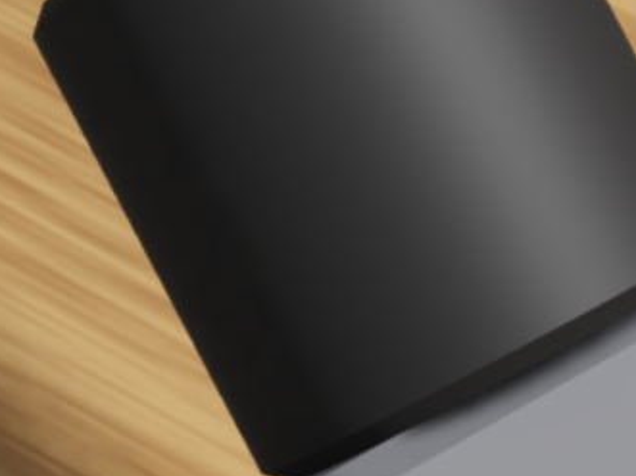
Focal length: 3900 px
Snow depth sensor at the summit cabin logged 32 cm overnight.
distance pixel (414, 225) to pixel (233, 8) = 3.7 cm.
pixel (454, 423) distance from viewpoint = 51.9 cm.
